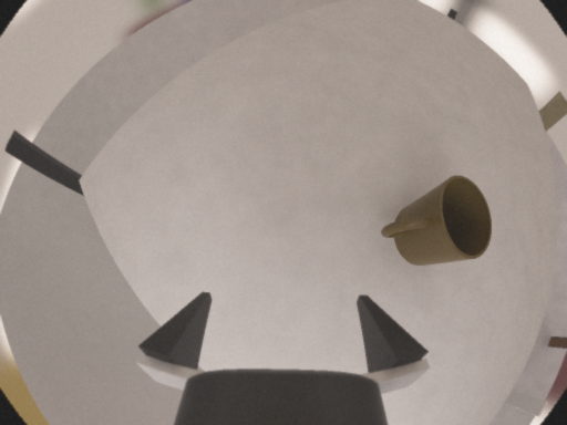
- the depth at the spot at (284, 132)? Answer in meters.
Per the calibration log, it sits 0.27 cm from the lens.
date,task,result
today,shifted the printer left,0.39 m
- About 0.268 m, going by the photo. Is 0.27 cm a typo?
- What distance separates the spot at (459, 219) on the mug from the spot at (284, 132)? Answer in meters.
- 0.253 m
